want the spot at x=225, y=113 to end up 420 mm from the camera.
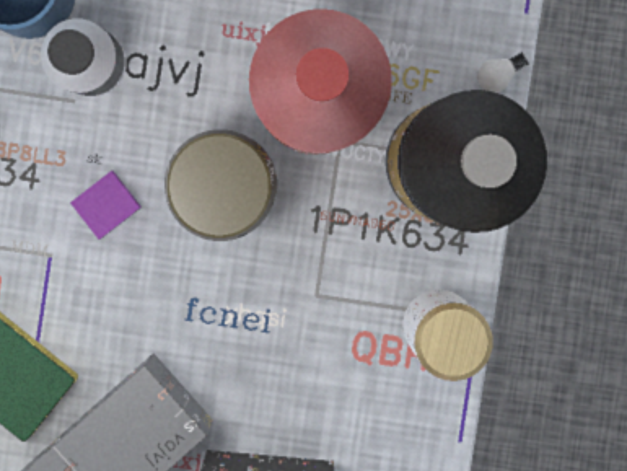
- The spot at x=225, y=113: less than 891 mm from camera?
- No
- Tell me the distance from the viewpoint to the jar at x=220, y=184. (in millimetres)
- Roughly 1204 mm from the viewpoint.
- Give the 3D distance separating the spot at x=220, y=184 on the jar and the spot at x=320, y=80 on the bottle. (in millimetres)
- 219 mm or so.
